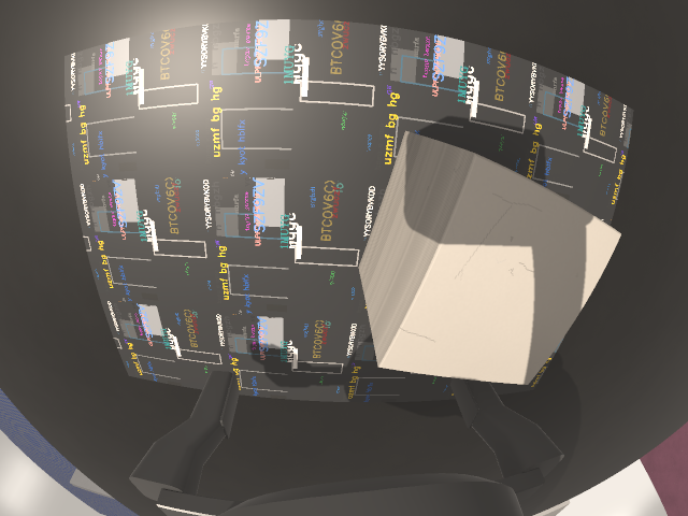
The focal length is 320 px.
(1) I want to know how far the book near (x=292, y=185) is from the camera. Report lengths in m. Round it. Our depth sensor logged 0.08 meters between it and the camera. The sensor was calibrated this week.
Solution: From what you told me, 0.08 meters.
